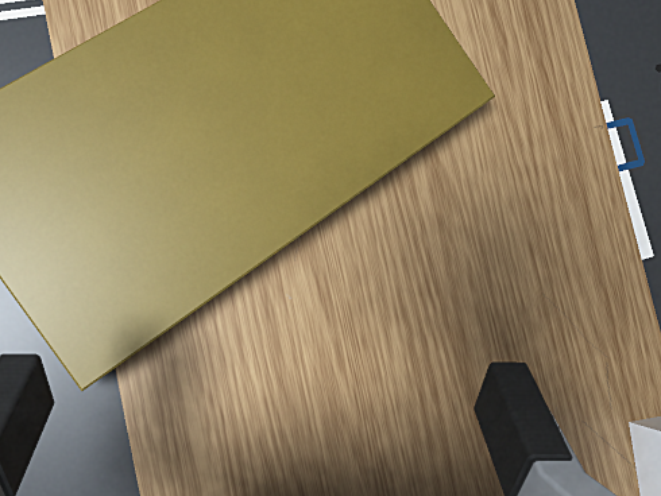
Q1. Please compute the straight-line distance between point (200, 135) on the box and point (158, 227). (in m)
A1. 0.038 m.

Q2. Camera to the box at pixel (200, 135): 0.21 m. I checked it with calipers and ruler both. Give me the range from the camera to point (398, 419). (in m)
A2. 0.247 m.

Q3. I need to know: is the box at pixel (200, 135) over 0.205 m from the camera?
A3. Yes.

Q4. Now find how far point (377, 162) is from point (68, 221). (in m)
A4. 0.124 m.

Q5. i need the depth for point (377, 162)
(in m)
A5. 0.229 m.

